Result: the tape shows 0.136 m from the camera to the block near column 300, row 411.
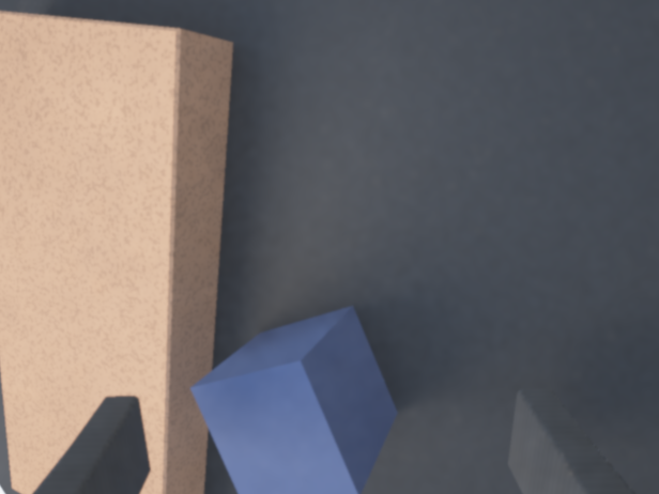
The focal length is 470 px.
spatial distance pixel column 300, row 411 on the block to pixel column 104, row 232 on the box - 0.097 m.
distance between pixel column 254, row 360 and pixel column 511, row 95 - 0.113 m.
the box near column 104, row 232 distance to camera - 0.169 m.
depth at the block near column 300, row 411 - 0.136 m.
